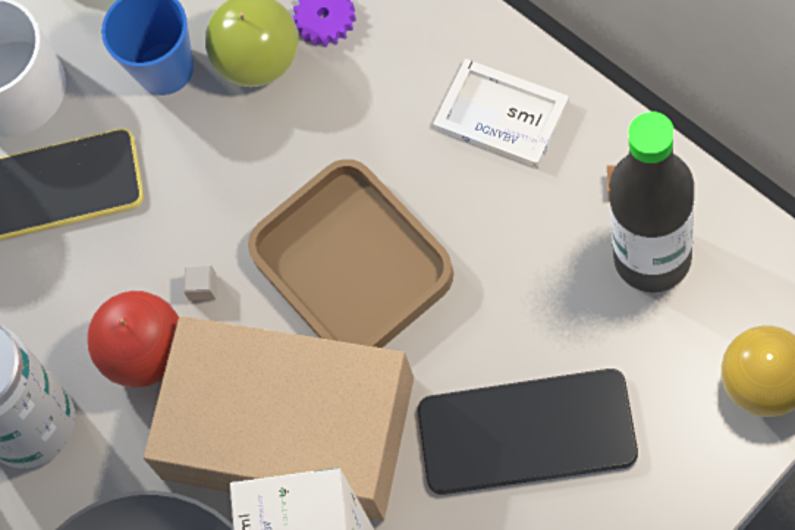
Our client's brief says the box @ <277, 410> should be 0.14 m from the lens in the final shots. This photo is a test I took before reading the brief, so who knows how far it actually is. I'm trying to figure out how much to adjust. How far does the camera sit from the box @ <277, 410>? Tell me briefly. Depth: 1.49 m.
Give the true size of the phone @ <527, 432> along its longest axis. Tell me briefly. Around 0.16 m, longest side.
